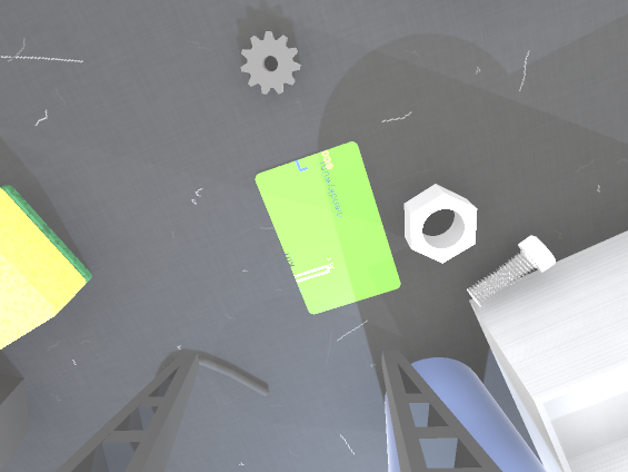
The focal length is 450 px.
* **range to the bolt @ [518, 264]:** 23.4 cm
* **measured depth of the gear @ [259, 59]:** 20 cm
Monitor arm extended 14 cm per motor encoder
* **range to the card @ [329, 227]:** 23.8 cm
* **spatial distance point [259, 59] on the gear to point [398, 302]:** 14.7 cm
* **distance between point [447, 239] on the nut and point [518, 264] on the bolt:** 4 cm
